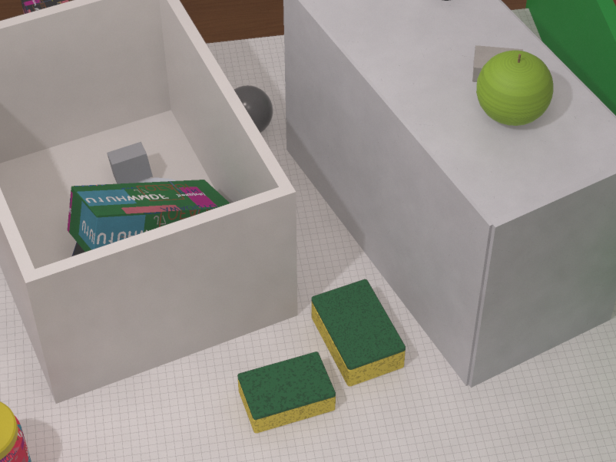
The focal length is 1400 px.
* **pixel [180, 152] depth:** 1.84 m
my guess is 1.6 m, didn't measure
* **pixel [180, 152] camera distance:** 1.84 m
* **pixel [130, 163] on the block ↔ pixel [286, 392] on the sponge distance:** 0.39 m
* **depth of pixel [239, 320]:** 1.62 m
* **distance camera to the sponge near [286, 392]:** 1.55 m
